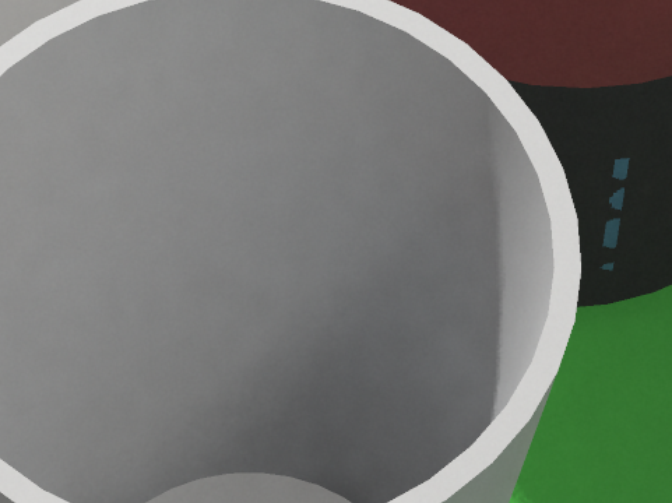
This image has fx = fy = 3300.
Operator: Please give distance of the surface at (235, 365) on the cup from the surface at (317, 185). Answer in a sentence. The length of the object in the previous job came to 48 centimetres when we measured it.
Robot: Measured in 3D, the distance from the surface at (235, 365) on the cup to the surface at (317, 185) is 4 centimetres.
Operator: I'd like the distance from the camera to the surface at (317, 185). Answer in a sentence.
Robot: The distance from the camera to the surface at (317, 185) is 41 centimetres.
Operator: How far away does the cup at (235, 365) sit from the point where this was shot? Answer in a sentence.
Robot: The z-distance from the camera to the cup at (235, 365) is 44 centimetres.
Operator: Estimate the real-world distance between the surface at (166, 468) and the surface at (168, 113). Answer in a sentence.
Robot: A straight line from the surface at (166, 468) to the surface at (168, 113) would be 7 centimetres long.
